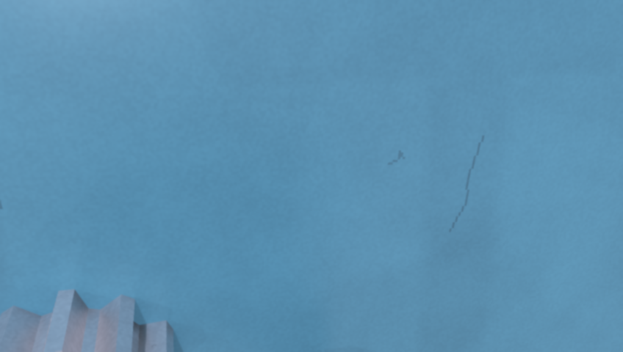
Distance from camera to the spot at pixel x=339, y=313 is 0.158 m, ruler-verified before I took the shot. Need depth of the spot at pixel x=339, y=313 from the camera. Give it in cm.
Using the given value, 15.8 centimetres.

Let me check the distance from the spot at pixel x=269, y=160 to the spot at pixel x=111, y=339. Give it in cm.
5.4 centimetres

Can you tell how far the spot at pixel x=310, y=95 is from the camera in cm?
It's 12.4 centimetres away.

